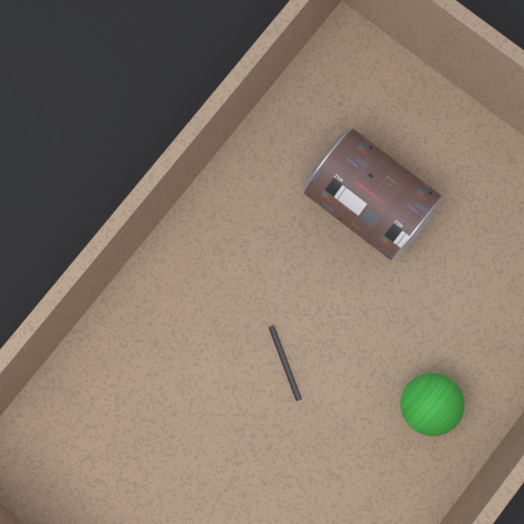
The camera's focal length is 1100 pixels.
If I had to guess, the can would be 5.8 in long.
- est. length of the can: 4.3 in
